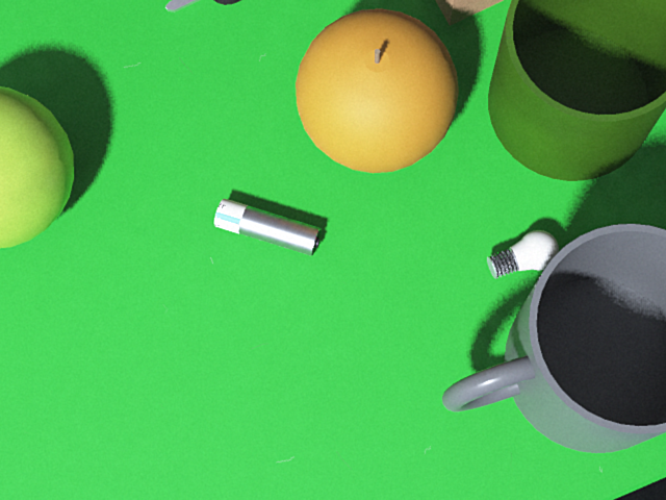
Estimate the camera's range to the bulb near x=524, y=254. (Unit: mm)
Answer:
Roughly 549 millimeters from the viewpoint.
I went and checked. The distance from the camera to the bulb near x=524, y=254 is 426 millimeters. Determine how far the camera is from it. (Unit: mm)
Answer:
The stated value is 426 millimeters.
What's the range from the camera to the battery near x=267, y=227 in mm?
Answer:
That's 434 millimeters.
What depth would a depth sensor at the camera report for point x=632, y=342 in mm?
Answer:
426 millimeters from the camera.
